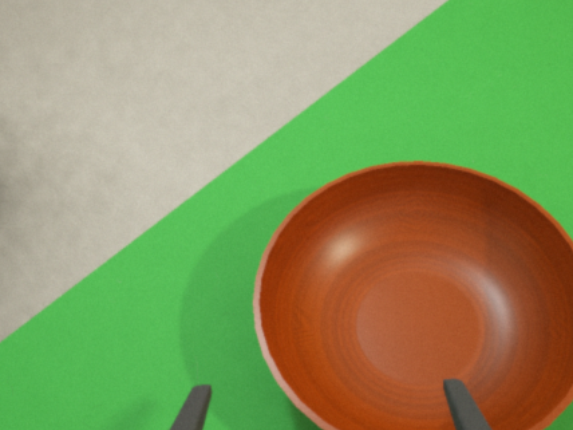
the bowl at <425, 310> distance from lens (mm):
331
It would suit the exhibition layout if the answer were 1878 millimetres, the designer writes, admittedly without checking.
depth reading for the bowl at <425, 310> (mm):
331
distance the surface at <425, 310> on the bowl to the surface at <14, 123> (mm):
1430
